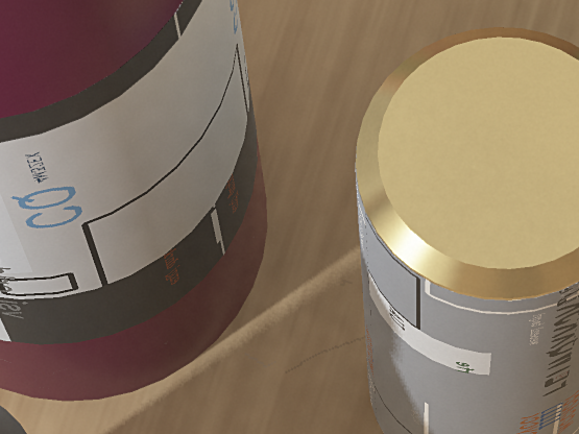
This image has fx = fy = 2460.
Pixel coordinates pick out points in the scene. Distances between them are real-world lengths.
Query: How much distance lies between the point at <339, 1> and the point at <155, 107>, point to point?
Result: 0.161 m
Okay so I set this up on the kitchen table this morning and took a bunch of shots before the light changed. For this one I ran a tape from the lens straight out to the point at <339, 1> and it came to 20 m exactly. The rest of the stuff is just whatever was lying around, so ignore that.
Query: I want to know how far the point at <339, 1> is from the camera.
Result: I think there's been a mix-up: it looks like 0.599 m, not 20 m.
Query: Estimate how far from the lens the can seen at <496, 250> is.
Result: 0.43 m
